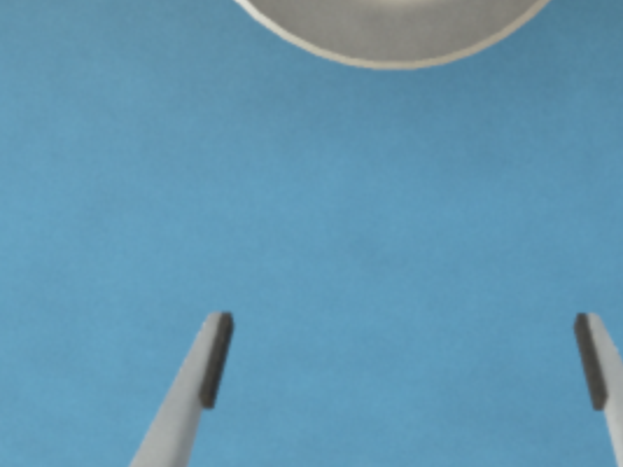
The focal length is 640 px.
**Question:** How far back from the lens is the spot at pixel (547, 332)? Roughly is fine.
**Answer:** Close to 0.41 m.

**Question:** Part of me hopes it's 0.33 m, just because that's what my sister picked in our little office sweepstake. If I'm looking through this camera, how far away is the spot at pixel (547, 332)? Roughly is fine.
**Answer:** About 0.41 m.

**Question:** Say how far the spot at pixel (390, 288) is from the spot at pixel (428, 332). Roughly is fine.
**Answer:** 0.05 m

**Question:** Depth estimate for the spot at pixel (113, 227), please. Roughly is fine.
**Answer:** Roughly 0.39 m from the viewpoint.

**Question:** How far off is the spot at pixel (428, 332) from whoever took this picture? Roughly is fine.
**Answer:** The camera is 0.43 m from the spot at pixel (428, 332).

